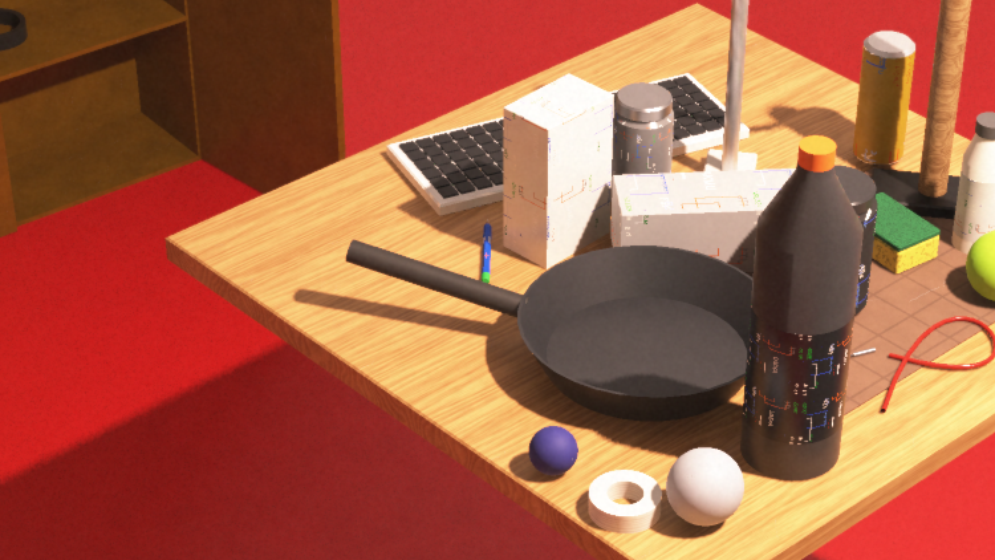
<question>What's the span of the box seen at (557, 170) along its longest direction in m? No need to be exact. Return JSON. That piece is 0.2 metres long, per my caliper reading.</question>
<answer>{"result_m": 0.2}</answer>
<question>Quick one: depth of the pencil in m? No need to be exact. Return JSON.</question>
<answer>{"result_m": 2.7}</answer>
